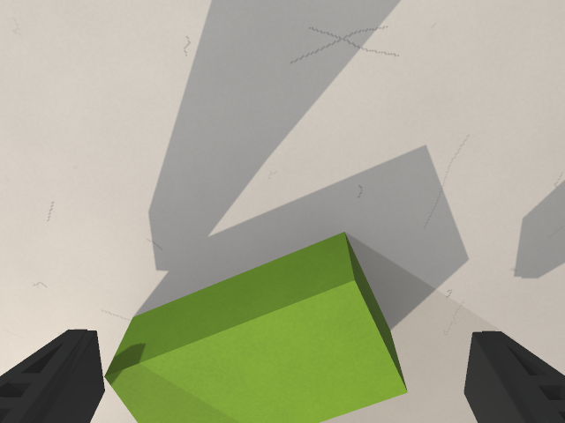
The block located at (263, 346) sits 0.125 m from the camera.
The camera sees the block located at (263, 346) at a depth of 0.125 m.
